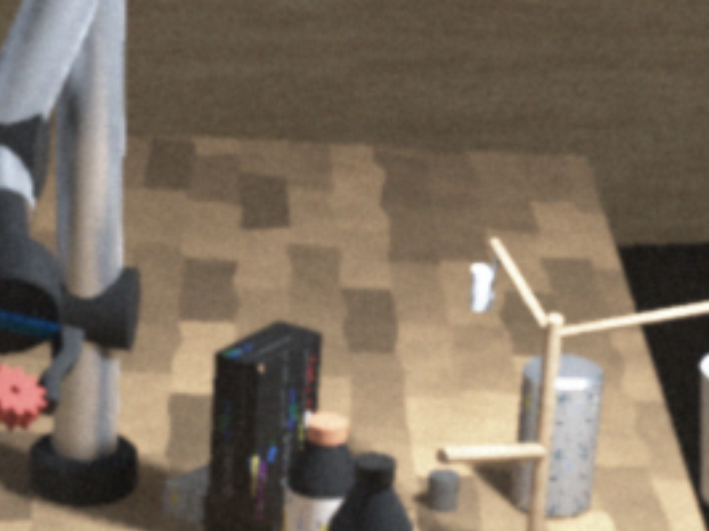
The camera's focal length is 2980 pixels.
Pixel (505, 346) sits 2.8m from the camera.
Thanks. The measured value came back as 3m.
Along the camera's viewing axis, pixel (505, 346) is 3m out.
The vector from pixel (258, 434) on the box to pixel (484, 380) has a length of 0.5m.
